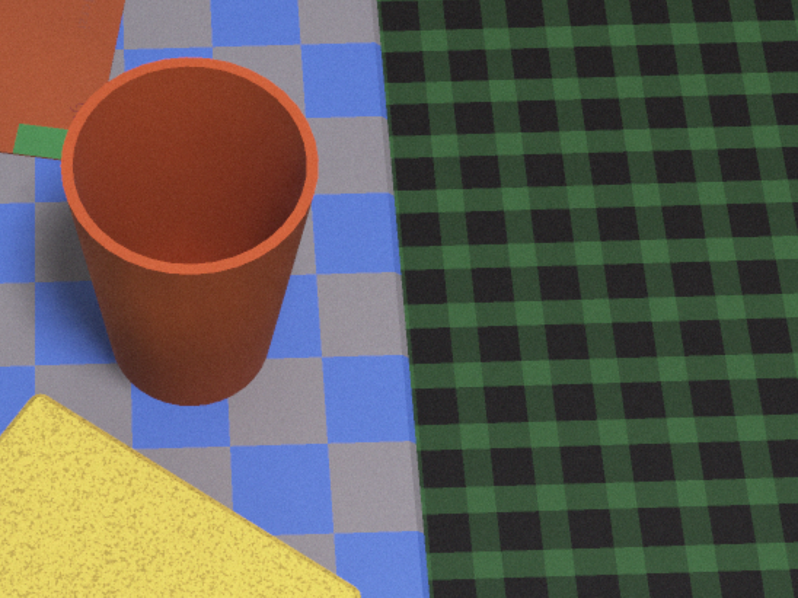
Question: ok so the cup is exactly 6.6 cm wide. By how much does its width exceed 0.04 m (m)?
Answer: That would be 0.026 m.

